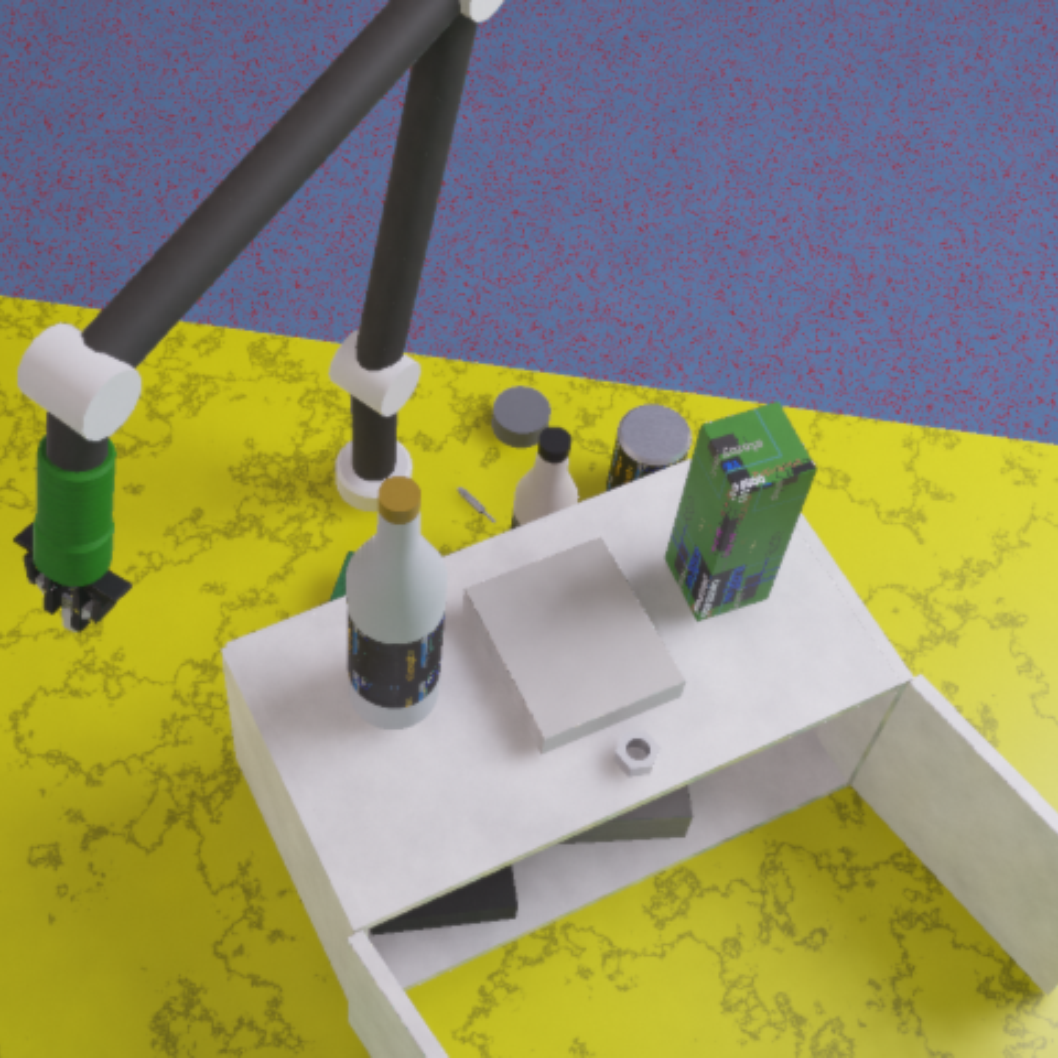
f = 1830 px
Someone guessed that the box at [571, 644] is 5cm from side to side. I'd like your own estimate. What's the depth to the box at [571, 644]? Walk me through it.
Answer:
Physical span ≈ 13.5 cm
Edge pixels: (503, 679), (640, 606)
Span in the image = √((640 − 503)² + (679 − 606)²) = 155 px
Distance from the camera = focal length × physical span ÷ span in the image = 1830 × 13.5 ÷ 155 = 159.4 cm
